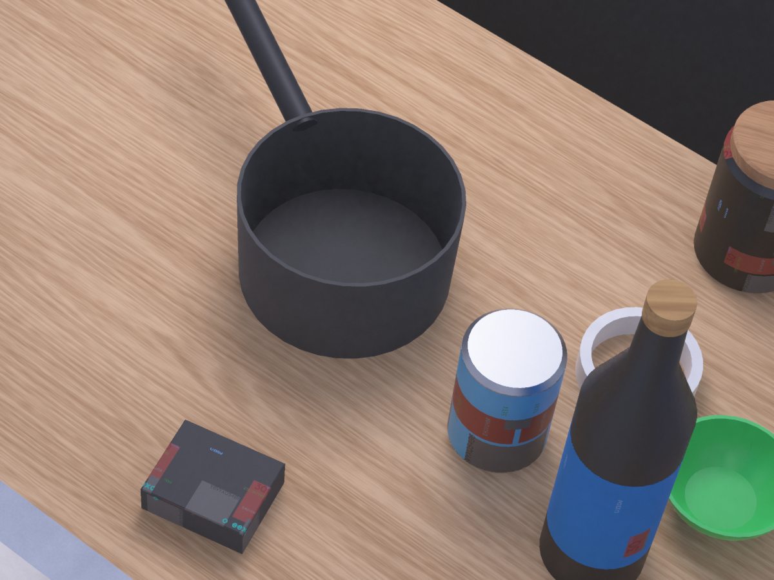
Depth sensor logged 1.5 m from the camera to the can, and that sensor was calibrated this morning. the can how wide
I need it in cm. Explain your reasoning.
Distance from the camera = 150.0 cm (given)
Edges: (455, 380), (556, 400)
Size in the image = √((556 - 455)² + (400 - 380)²) = 103 px
Focal length ≈ 1970 px
True size = distance from the camera × size in the image / focal length = 150.0 × 103 / 1970 = 7.8 cm
